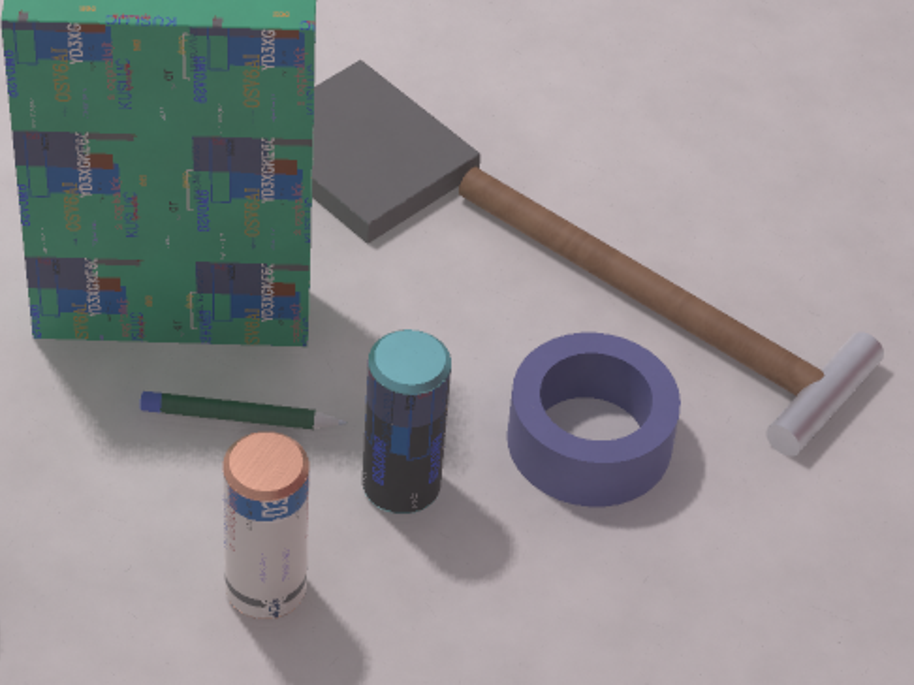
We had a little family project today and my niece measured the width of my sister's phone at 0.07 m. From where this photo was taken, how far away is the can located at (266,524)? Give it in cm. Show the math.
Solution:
Actual span ~ 5.1 cm
Edges: (224, 525), (307, 525)
Span in pixels = 307 - 224 = 83 px
Focal length ~ 2480 px
Distance from the camera = focal length * actual span / span in pixels = 2480 * 5.1 / 83 = 152.4 cm
